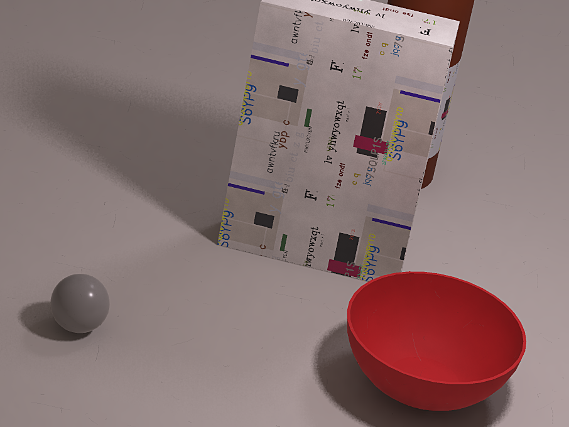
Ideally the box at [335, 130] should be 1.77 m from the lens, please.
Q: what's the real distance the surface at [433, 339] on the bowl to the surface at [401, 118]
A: My estimate is 0.22 m.
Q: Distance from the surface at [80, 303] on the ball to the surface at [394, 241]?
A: My estimate is 0.34 m.
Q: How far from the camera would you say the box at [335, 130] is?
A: It's roughly 2.46 m from the lens.
